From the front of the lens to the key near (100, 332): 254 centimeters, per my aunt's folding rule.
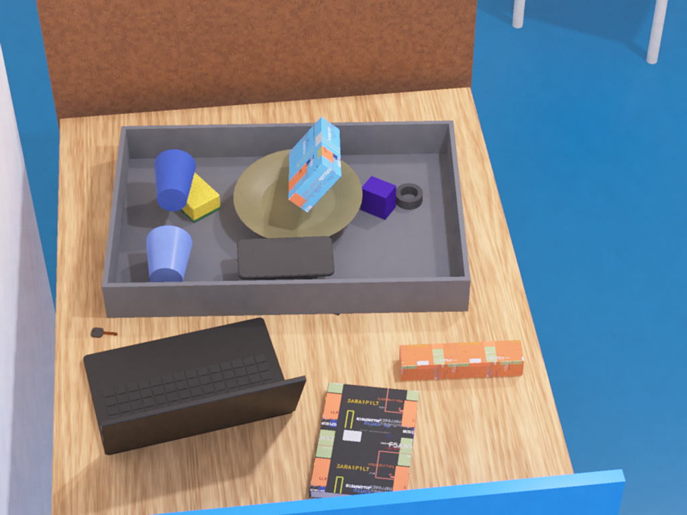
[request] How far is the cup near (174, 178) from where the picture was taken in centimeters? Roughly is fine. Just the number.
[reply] 265
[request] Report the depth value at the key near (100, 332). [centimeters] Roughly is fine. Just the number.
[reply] 254
